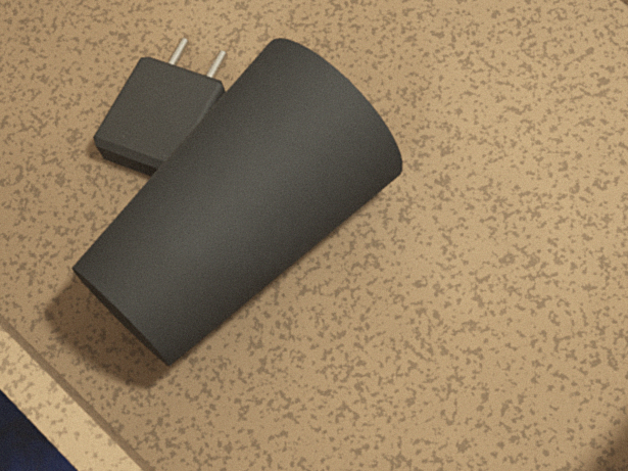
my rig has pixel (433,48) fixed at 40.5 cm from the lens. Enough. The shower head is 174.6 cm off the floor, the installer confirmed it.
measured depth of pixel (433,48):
40.5 cm
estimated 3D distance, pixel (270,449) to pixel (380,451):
3.5 cm
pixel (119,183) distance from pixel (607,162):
17.4 cm
